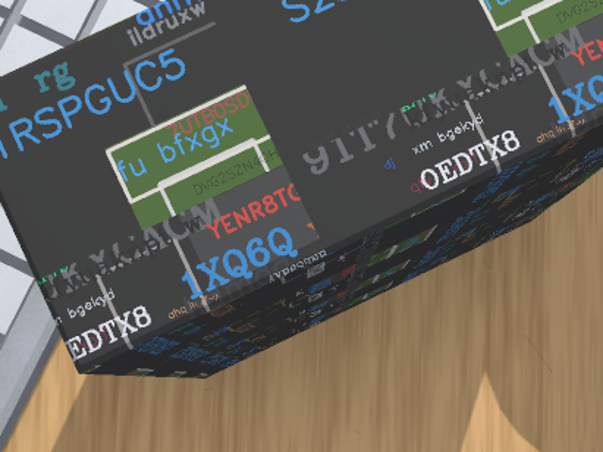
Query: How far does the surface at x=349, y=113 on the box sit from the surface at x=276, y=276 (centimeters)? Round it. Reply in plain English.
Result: The surface at x=349, y=113 on the box and the surface at x=276, y=276 are 2 centimetres apart.
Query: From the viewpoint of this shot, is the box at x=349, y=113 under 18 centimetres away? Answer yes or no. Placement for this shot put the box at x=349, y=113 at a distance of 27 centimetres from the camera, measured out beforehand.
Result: no
